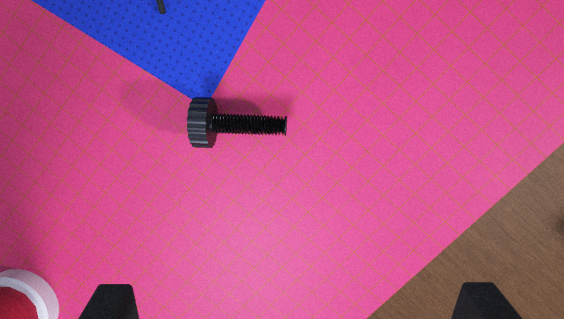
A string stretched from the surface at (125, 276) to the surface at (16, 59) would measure 10.2 inches.
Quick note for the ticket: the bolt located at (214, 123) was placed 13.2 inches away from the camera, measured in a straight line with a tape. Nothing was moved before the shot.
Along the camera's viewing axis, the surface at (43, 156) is 15.3 inches out.
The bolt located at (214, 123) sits 13.2 inches from the camera.
